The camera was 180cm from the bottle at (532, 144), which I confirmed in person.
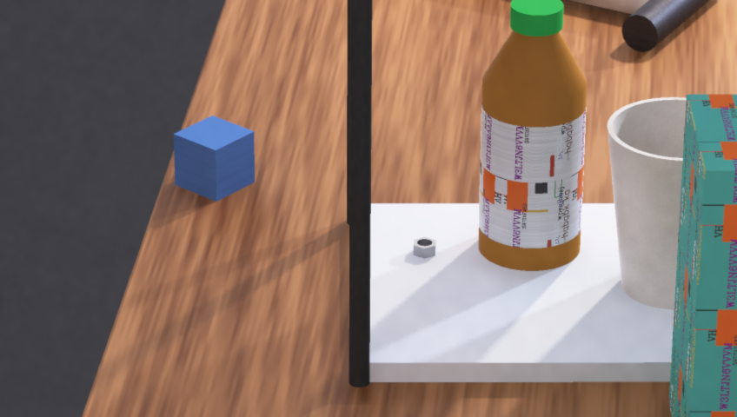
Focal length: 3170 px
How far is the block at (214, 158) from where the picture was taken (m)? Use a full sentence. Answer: In camera coordinates, the block at (214, 158) has a depth of 1.93 meters.
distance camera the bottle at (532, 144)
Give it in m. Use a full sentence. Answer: The z-distance from the camera to the bottle at (532, 144) is 1.8 meters.
